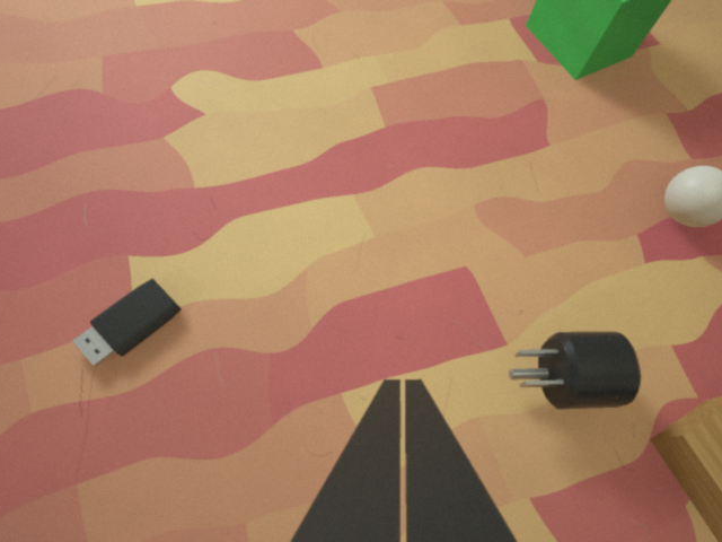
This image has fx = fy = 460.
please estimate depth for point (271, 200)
In camera coordinates, point (271, 200) has a depth of 23.7 cm.
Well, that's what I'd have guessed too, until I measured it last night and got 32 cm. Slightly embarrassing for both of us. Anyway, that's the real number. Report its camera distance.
Seen from the camera, point (271, 200) lies at a depth of 32 cm.
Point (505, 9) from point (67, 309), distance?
Measured in 3D, the distance from point (505, 9) to point (67, 309) is 42.2 cm.
